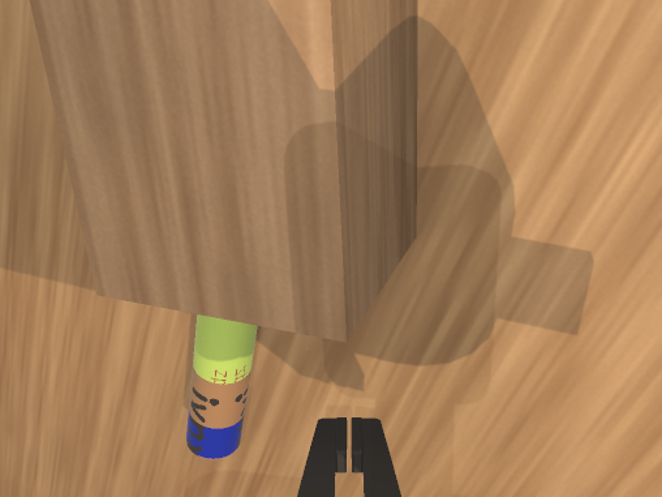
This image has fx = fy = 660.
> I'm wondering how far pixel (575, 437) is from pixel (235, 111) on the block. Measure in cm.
Roughly 10.2 centimeters
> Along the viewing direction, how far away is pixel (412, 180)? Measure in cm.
Roughly 12.8 centimeters
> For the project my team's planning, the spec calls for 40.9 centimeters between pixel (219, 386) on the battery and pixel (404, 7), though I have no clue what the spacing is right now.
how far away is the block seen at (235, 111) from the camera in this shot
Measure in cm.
Roughly 9.4 centimeters
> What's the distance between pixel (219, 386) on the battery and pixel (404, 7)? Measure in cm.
Roughly 9.6 centimeters
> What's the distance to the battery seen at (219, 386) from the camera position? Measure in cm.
Roughly 15.9 centimeters
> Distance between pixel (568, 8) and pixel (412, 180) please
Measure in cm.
Roughly 4.1 centimeters
